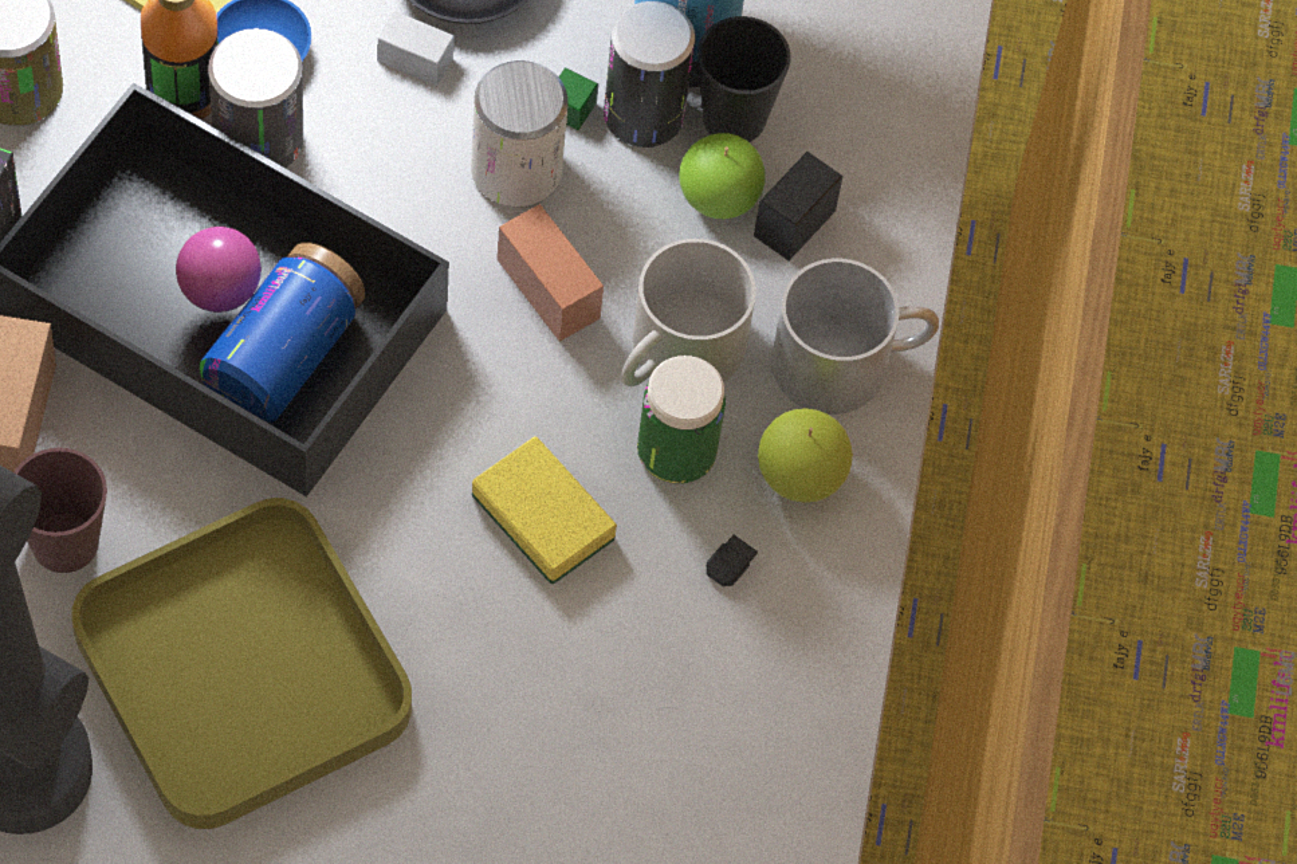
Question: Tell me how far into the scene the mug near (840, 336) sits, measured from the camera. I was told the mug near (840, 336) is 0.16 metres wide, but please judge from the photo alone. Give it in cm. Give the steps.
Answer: True size ~ 11.8 cm
Opposite edges: (781, 390), (887, 281)
Apparent size = sqrt((887 - 781)**2 + (390 - 281)**2) = 152 px
Focal length ~ 3860 px
Distance = focal length * true size / apparent size = 3860 * 11.8 / 152 = 299.7 cm
